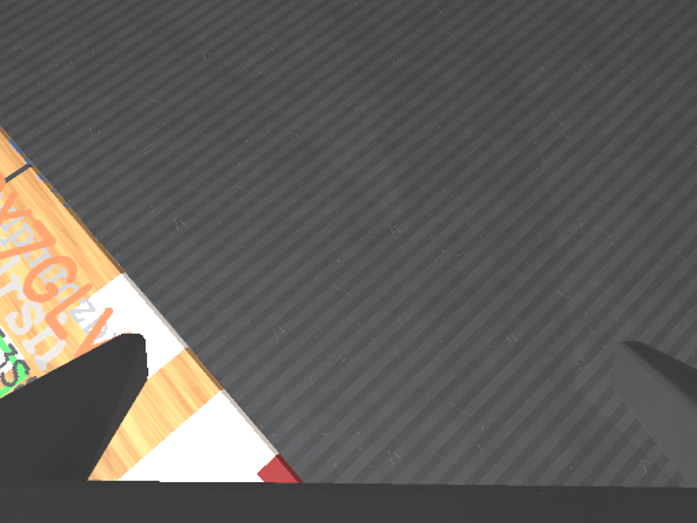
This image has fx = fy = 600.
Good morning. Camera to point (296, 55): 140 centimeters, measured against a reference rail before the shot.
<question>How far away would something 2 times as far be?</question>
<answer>280 centimeters</answer>
